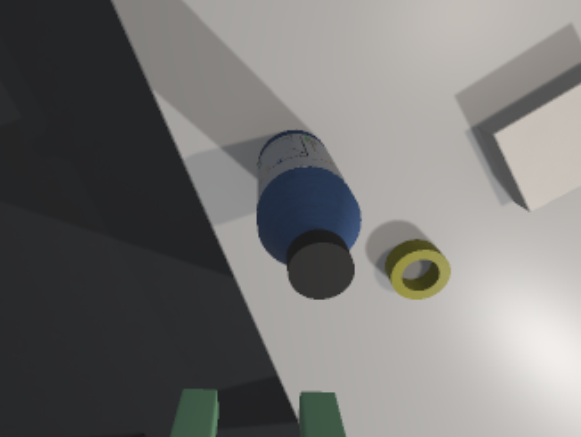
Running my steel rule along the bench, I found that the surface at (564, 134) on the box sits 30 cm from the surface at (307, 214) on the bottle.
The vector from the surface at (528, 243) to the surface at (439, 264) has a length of 11 cm.
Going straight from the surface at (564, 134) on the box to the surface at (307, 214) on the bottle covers 30 cm.
